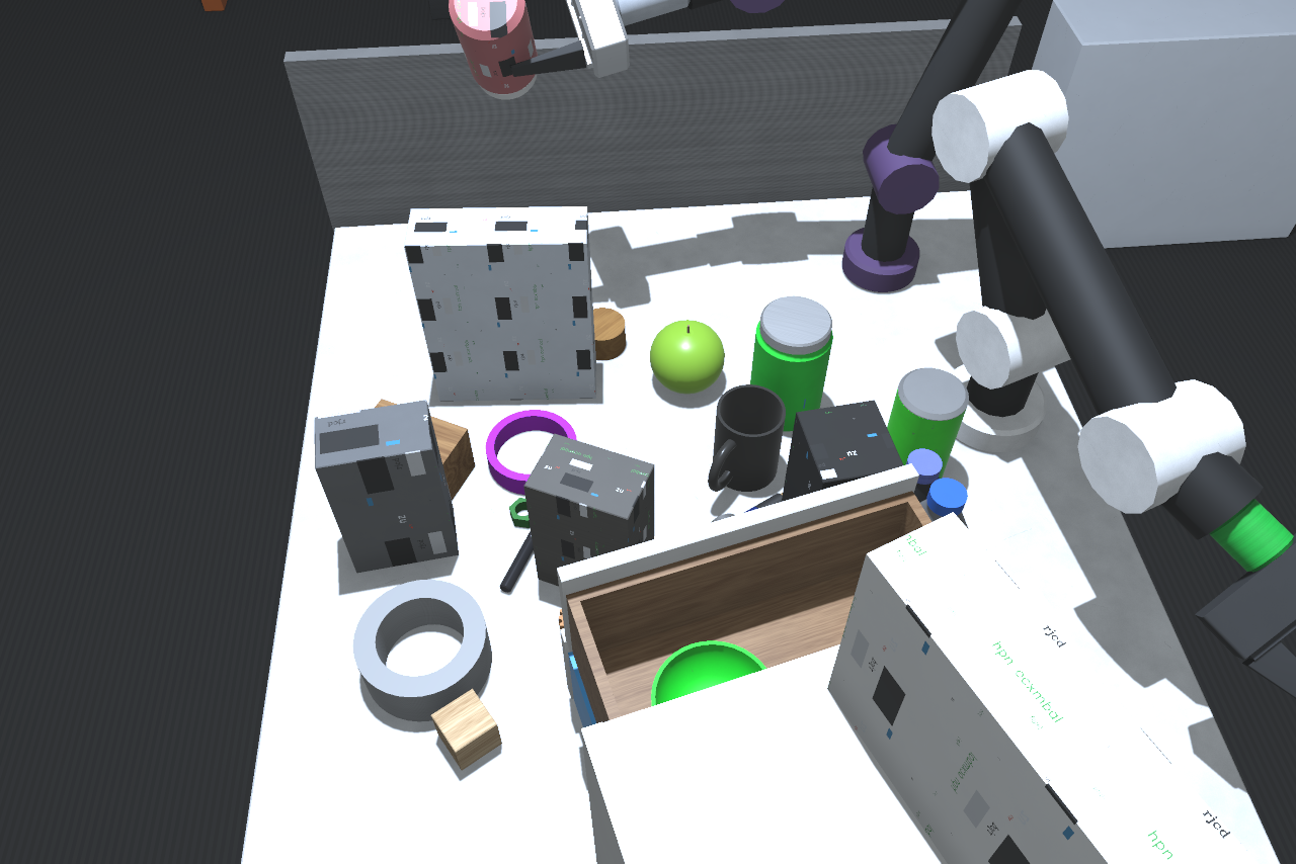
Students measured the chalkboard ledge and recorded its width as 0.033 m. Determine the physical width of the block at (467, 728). 0.042 m
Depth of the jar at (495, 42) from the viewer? 0.947 m
